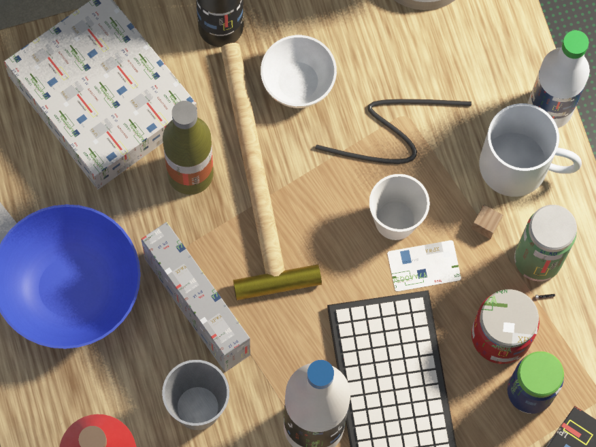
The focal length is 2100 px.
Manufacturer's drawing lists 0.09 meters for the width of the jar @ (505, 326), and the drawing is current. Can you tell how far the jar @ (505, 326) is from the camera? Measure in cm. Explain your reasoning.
Real size ≈ 9.0 cm (your figure)
Endpoints: (477, 312), (533, 340)
Apparent size = √((533 - 477)² + (340 - 312)²) = 63 px
Distance = focal length · real size / apparent size = 2100 · 9.0 / 63 = 300.0 cm
